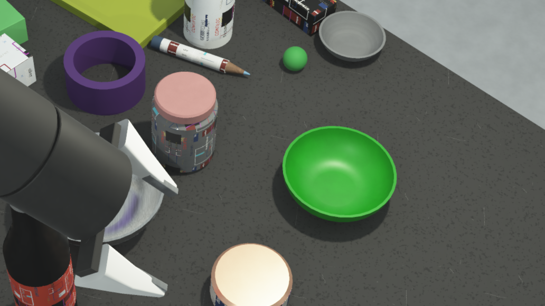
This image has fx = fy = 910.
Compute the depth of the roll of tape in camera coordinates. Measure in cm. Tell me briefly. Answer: Relative to the camera, the roll of tape sits at a depth of 116 cm.
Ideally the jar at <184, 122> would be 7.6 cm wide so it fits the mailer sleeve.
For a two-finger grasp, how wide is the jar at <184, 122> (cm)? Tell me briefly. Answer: The span of the jar at <184, 122> from edge to edge is 7.2 cm.
